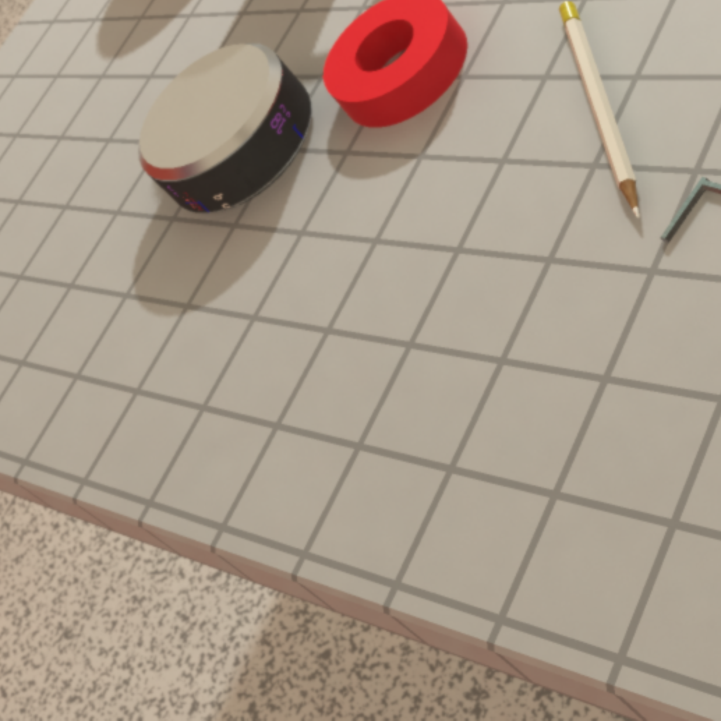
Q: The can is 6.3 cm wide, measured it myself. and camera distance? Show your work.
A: Real size = 6.3 cm, as given
Edge pixels: (165, 189), (287, 67)
Size in pixels = √((287 - 165)² + (189 - 67)²) = 173 px
Focal length ≈ 1430 px
Depth = focal length × real size / size in pixels = 1430 × 6.3 / 173 = 52.1 cm
